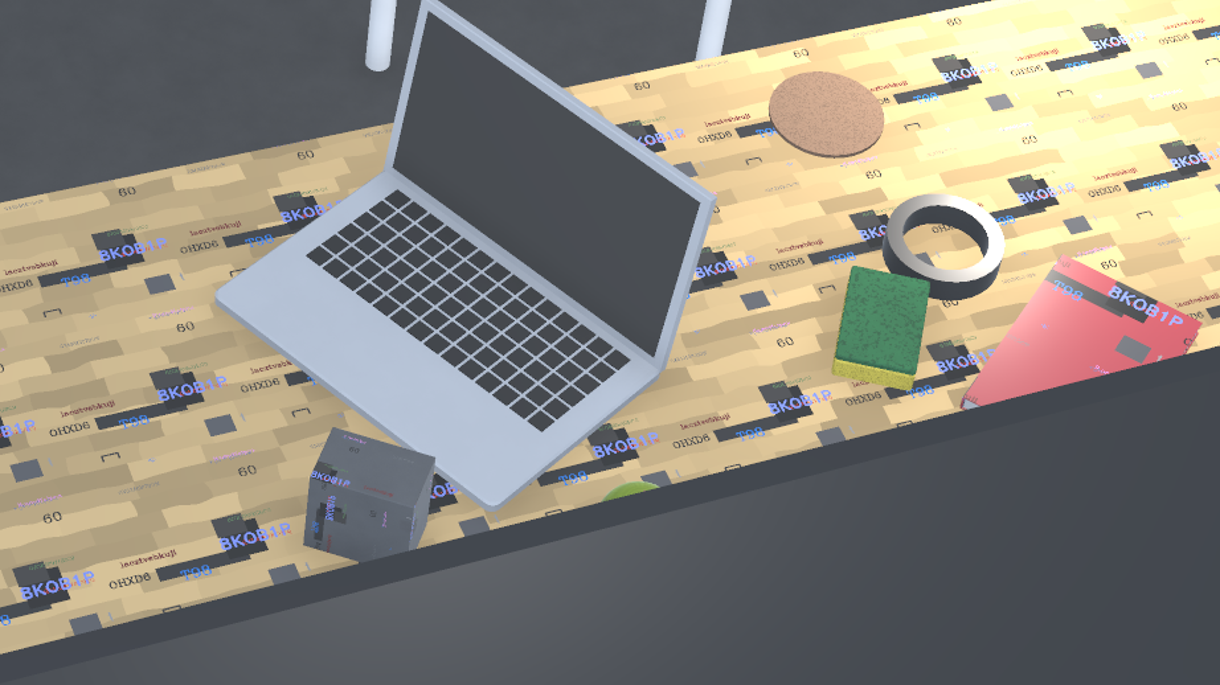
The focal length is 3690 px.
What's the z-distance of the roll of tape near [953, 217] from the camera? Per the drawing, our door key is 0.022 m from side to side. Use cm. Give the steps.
Physical size ≈ 10.3 cm
Opposite edges: (885, 230), (1000, 263)
Size in pixels = √((1000 - 885)² + (263 - 230)²) = 120 px
Distance from the camera = focal length × physical size / size in pixels = 3690 × 10.3 / 120 = 316.7 cm
